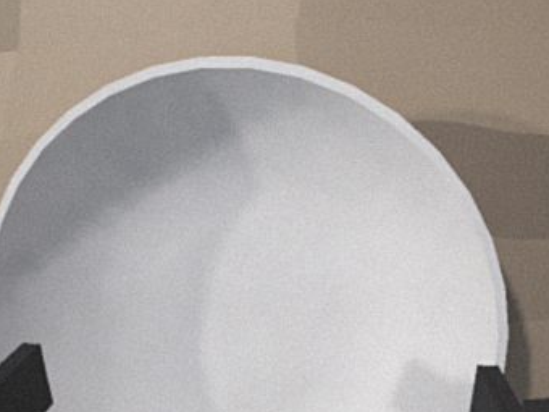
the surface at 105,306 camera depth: 17.9 centimeters
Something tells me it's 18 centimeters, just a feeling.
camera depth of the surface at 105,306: 17.9 centimeters
